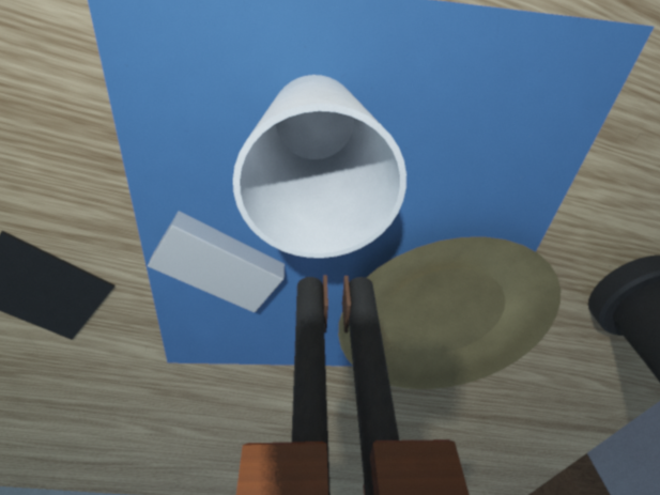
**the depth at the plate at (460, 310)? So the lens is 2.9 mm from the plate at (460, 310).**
2.9 mm can't be right. It looks like about 390 mm.

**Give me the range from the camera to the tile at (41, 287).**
~346 mm

